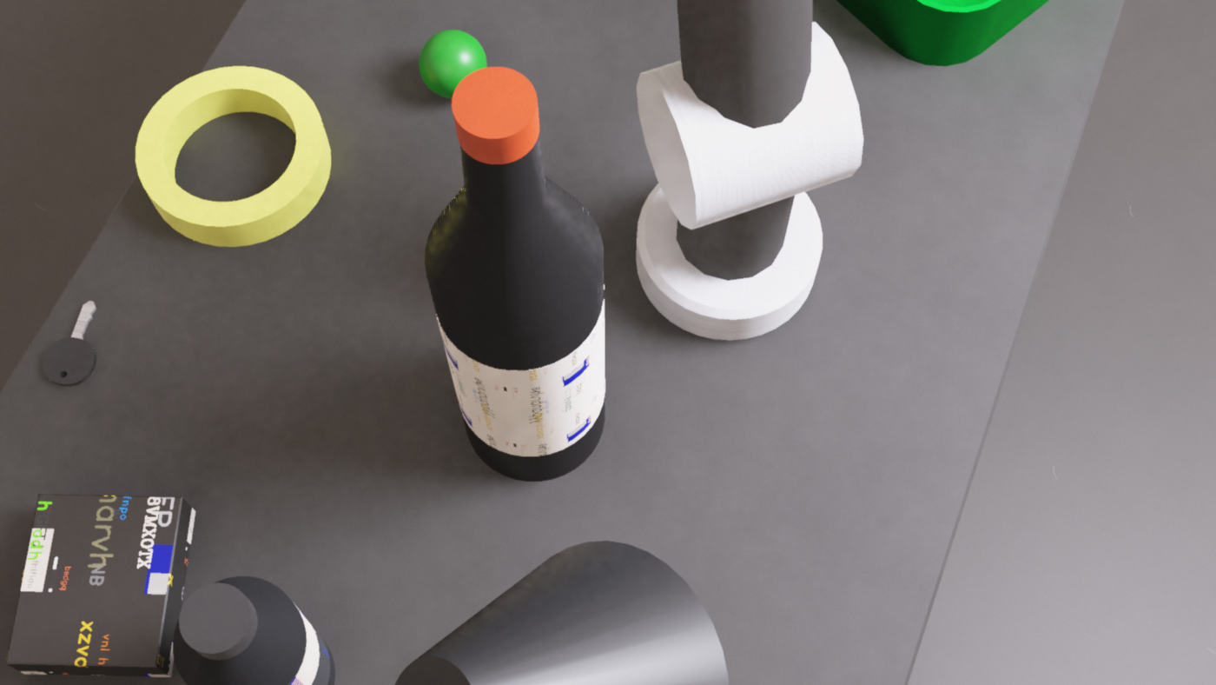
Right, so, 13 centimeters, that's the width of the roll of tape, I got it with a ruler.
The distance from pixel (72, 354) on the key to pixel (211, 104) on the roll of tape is 20.7 centimeters.
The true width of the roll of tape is 13 centimeters.
